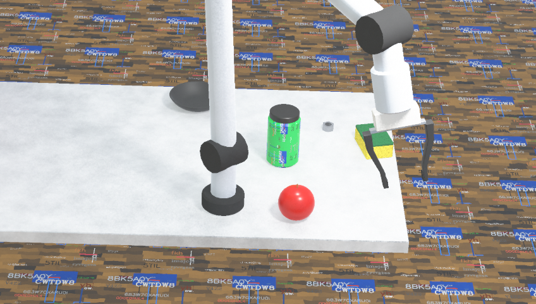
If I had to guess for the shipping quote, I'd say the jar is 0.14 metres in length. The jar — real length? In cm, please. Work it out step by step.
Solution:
Depth: about 330.4 cm
Opposite edges: (282, 167), (284, 104)
Apparent span = sqrt((284 - 282)^2 + (167 - 104)^2) = 63 px
Focal length: about 1460 px
Actual span = depth * apparent span / focal length = 330.4 * 63 / 1460 = 14.3 cm
